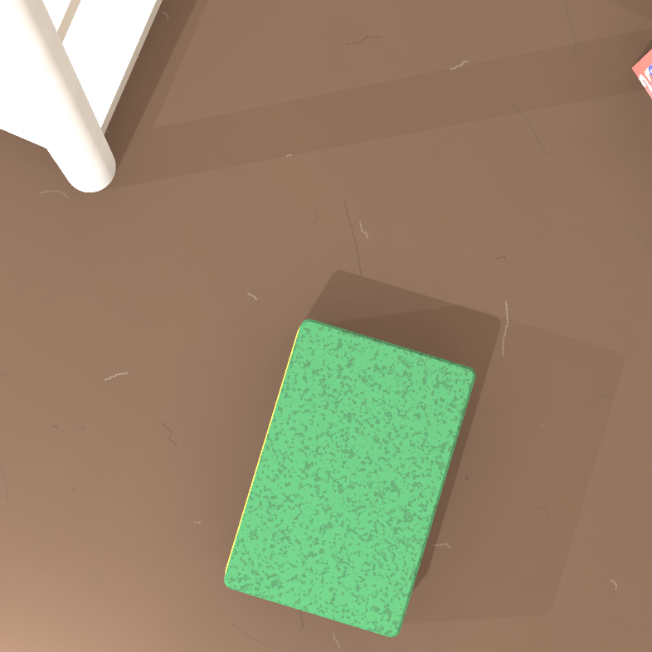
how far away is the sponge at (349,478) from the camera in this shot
Somewhere near 21.3 in.

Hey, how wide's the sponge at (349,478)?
Looks like 2.4 in.

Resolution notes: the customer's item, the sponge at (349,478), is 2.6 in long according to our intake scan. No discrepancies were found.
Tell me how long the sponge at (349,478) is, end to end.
2.6 in.

